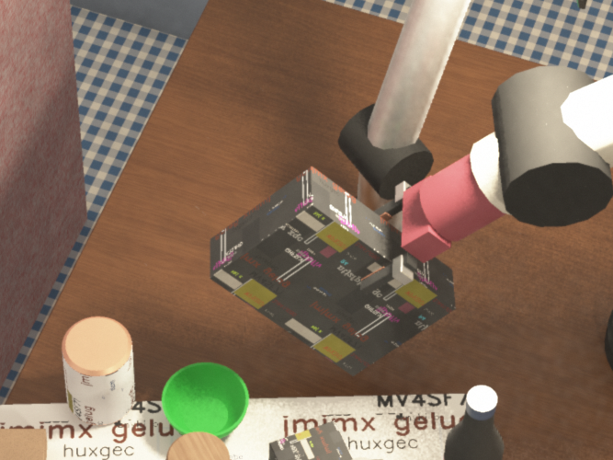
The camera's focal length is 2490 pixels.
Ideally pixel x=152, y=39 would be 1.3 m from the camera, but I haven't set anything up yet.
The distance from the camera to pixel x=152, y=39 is 3.86 m.
